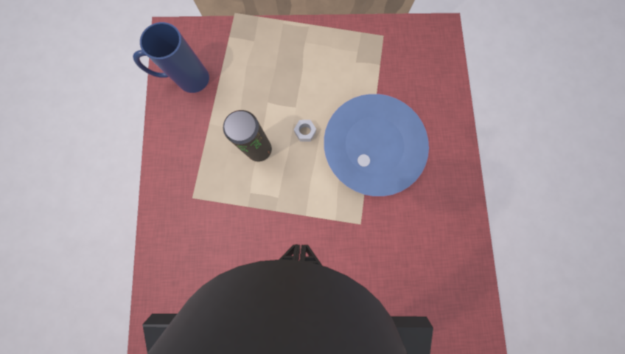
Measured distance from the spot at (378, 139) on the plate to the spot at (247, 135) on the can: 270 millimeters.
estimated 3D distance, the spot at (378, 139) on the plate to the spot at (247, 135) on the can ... 270 millimeters
